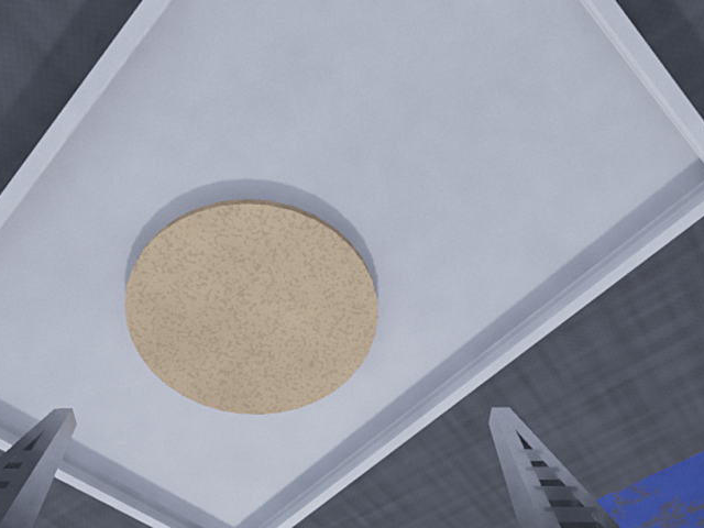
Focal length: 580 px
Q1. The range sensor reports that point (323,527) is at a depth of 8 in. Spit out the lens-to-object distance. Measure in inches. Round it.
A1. 8 in

